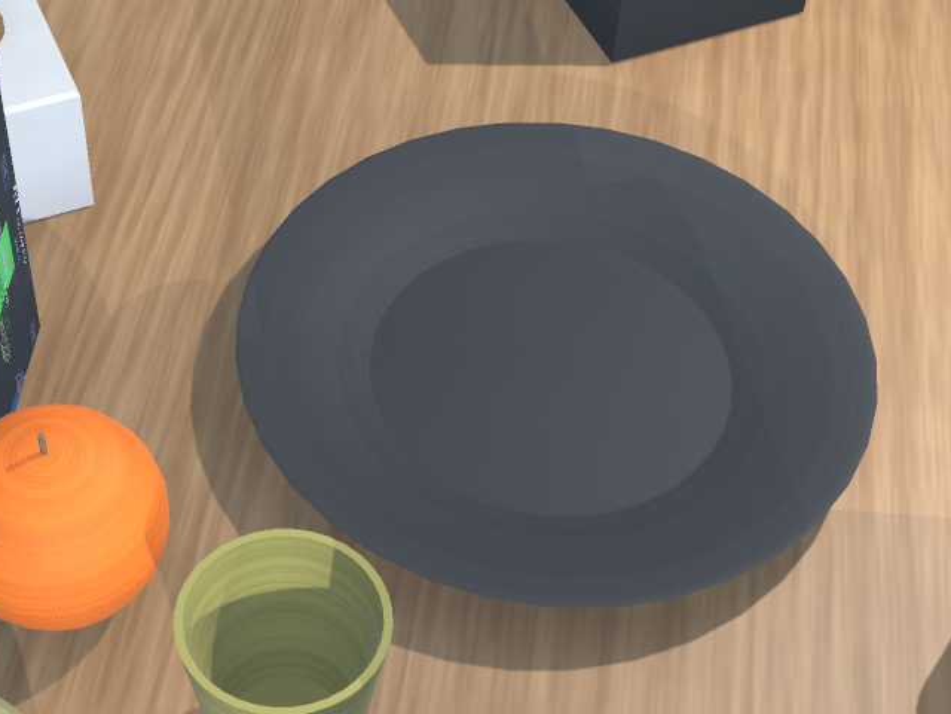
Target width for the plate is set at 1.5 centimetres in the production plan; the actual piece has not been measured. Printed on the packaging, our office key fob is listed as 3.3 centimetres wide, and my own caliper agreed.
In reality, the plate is 26.1 centimetres wide.
